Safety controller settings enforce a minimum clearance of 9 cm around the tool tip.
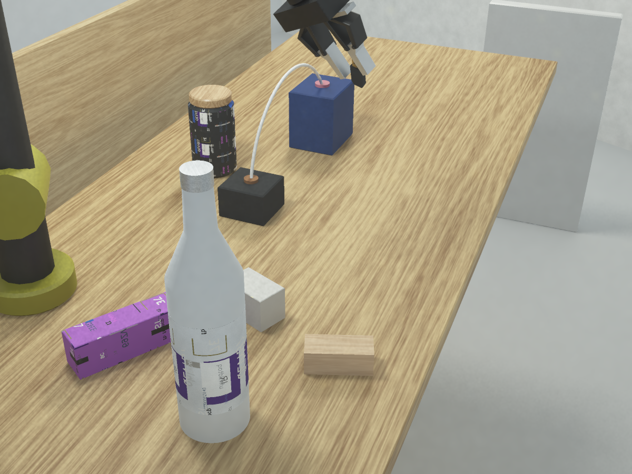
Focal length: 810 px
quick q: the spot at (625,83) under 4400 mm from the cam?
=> yep
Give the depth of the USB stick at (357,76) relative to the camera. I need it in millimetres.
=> 1003 mm
